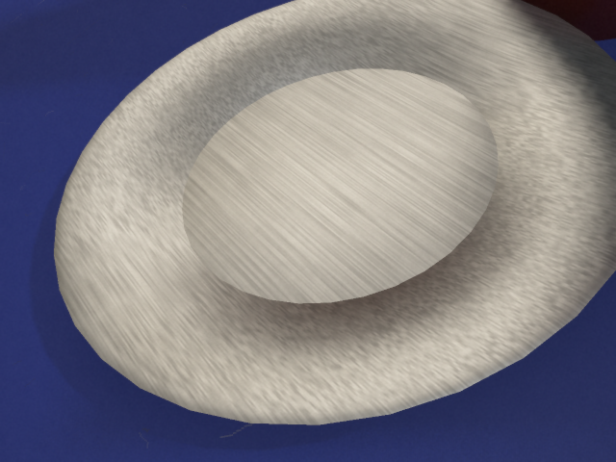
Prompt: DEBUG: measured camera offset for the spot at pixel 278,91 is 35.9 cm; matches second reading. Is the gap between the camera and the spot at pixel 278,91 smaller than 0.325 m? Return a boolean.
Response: False

